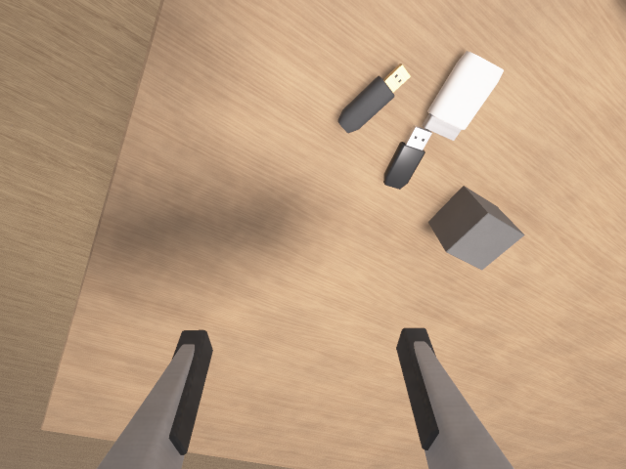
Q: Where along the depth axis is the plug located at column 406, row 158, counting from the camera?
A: 20.2 cm
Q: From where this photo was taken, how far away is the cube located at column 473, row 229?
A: 20.2 cm
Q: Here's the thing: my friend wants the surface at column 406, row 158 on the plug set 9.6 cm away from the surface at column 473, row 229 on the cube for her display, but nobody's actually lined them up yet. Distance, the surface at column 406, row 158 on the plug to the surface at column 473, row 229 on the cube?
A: 6.3 cm
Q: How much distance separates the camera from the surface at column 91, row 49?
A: 78.5 cm
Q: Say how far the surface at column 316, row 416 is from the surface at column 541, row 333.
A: 30.3 cm
